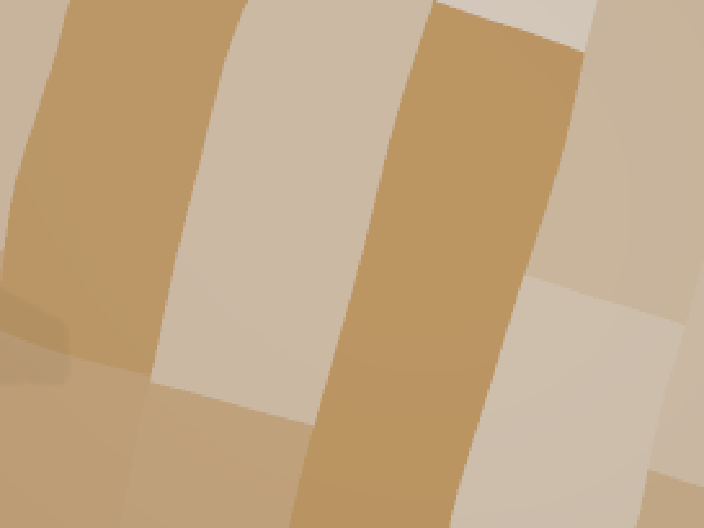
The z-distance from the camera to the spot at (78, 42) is 23.4 centimeters.
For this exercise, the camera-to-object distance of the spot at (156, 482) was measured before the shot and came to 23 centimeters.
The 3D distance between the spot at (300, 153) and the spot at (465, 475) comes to 8.2 centimeters.
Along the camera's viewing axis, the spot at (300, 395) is 22.3 centimeters out.
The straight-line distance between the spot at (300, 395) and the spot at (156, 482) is 4 centimeters.
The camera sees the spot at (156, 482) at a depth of 23 centimeters.
